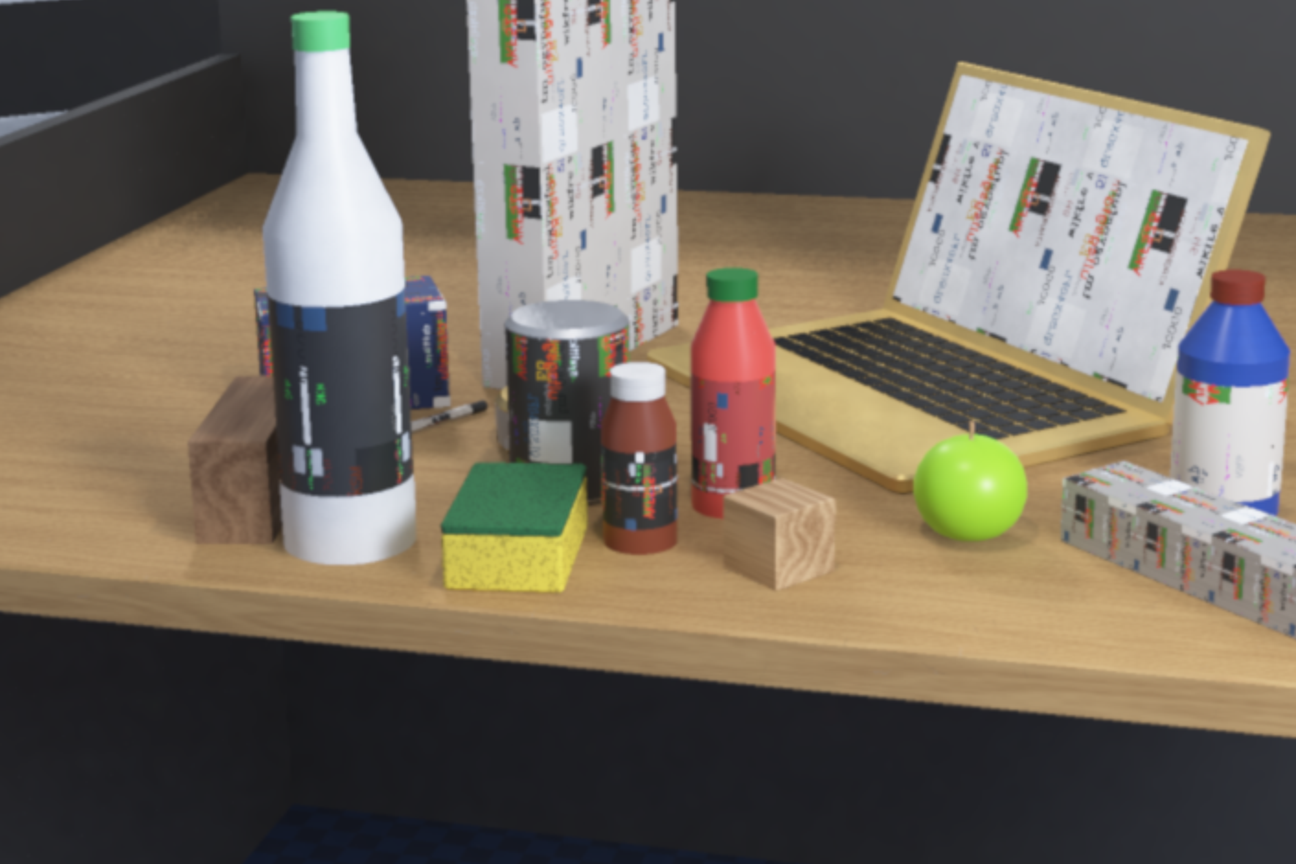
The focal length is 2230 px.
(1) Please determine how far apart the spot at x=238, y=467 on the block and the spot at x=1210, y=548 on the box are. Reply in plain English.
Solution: Straight line: 53.7cm.
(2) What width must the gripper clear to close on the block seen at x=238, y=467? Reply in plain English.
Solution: It measures about 5cm.
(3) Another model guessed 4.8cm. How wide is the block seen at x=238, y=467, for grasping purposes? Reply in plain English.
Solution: 5cm or so.
